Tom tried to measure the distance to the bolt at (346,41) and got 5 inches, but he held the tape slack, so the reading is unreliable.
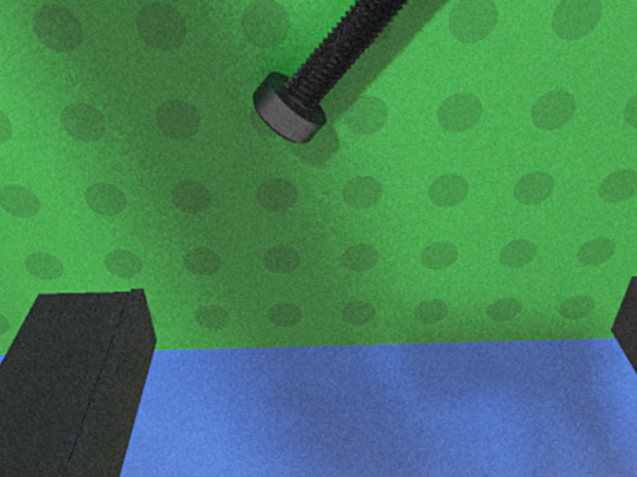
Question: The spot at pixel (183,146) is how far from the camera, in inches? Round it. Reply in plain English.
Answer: Approximately 8 inches.

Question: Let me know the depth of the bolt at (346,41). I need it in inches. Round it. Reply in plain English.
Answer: I'd estimate 6 inches.

